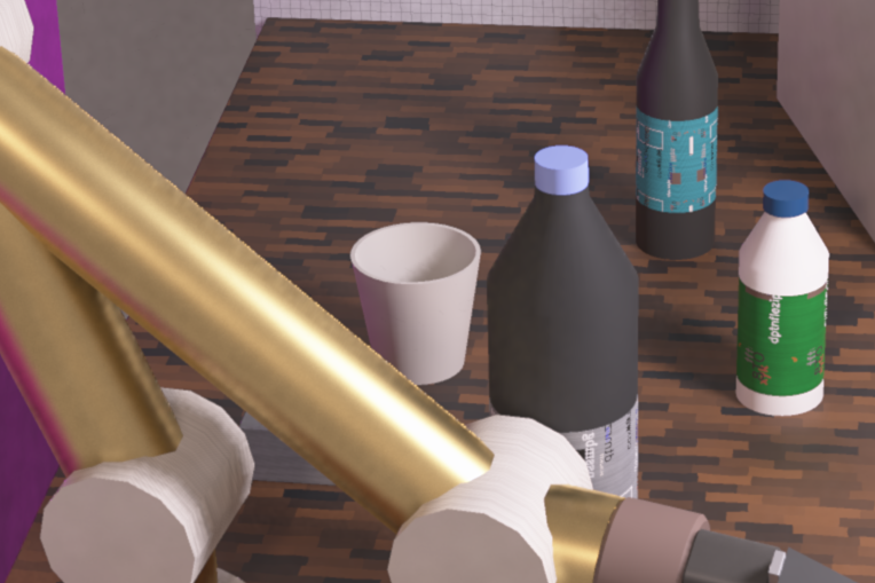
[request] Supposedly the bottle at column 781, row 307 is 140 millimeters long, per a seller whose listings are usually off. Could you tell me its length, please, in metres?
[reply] 0.16
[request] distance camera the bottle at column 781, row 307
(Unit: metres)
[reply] 1.99
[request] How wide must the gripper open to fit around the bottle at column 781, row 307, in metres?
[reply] 0.06
